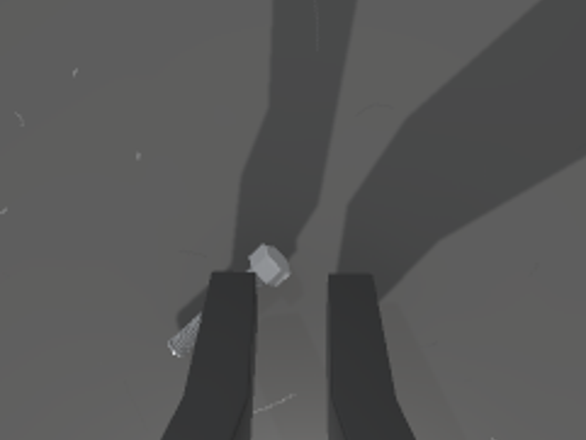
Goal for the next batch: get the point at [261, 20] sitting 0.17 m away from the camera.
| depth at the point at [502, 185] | 0.14 m |
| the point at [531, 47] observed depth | 0.134 m |
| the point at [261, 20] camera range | 0.141 m |
